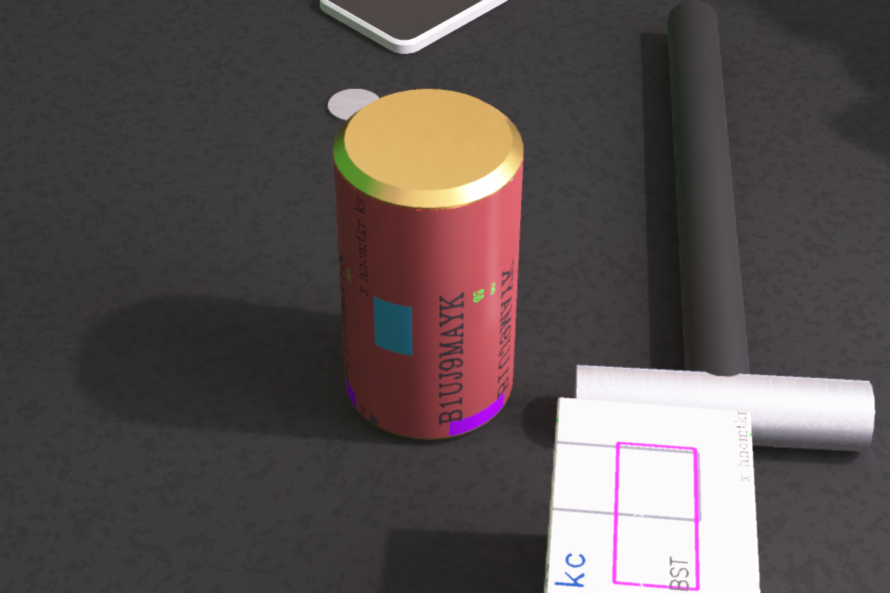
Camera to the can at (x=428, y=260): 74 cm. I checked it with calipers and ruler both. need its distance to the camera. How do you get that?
Depth ≈ 74.0 cm, as given
No estimate is needed, so the answer is 74.0 cm.
